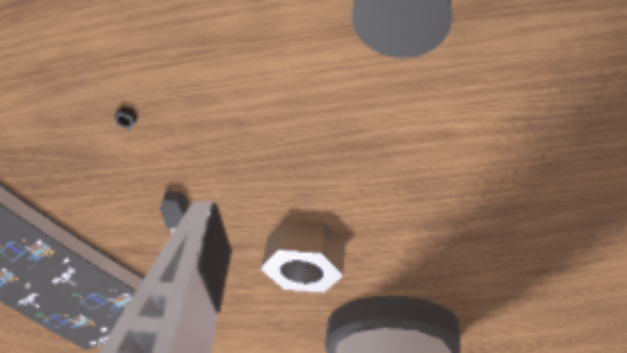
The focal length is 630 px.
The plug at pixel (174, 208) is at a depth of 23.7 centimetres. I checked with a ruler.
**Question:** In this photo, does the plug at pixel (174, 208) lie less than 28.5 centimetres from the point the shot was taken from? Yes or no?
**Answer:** Yes

